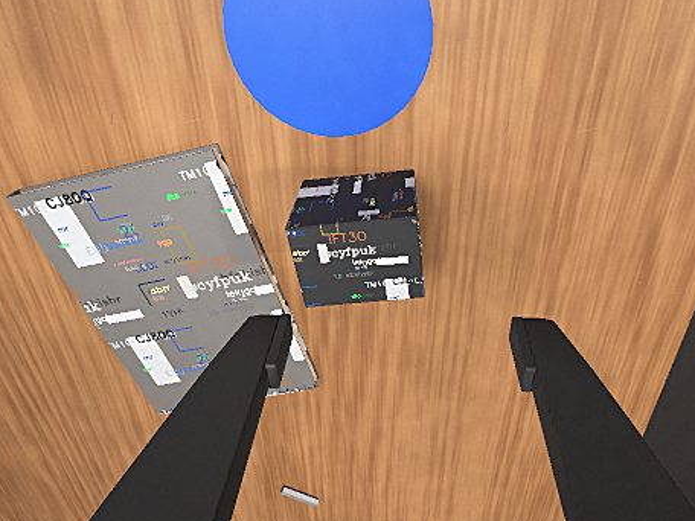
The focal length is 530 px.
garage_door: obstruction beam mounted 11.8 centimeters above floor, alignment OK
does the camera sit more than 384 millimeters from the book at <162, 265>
no
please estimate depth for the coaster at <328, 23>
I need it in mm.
252 millimeters
